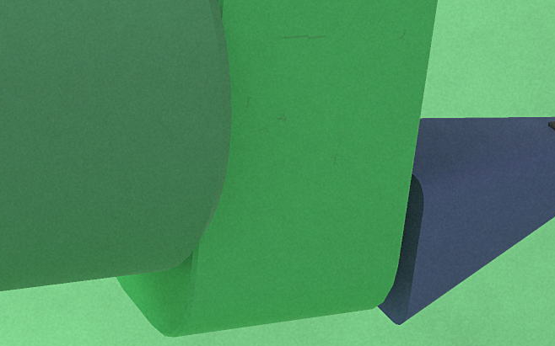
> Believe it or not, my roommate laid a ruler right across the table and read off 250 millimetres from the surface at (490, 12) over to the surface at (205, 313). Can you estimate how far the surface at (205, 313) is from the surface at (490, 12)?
250 millimetres
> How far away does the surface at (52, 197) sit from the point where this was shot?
approx. 427 millimetres
